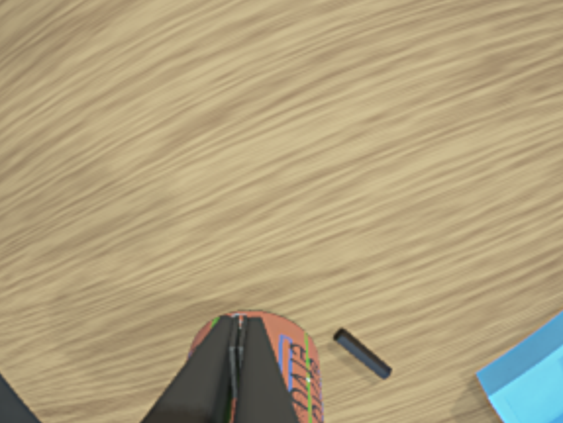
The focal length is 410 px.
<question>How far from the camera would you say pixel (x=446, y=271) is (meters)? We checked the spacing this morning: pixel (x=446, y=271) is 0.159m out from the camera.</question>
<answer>0.159m.</answer>
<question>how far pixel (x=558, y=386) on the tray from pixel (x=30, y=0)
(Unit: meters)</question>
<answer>~0.315m.</answer>
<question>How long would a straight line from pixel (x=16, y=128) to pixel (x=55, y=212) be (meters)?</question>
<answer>~0.039m.</answer>
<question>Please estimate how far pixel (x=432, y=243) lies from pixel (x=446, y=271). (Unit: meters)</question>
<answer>~0.015m.</answer>
